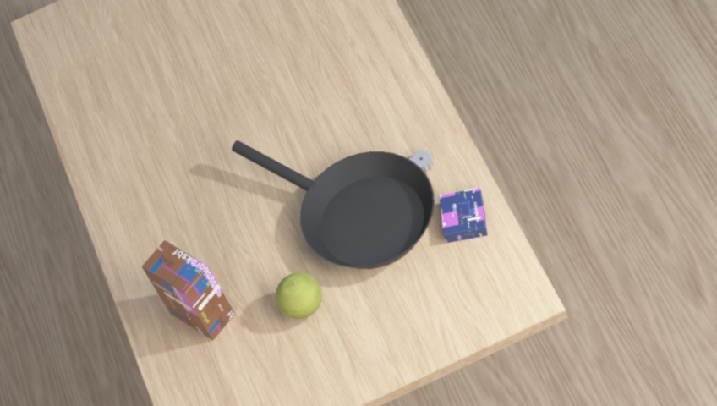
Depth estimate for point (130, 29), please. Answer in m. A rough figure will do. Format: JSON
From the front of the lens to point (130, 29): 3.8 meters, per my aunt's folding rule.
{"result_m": 3.8}
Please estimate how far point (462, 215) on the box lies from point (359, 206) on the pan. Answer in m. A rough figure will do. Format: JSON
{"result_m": 0.2}
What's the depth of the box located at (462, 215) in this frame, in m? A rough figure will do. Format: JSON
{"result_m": 3.4}
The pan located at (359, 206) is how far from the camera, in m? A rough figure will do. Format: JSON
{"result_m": 3.4}
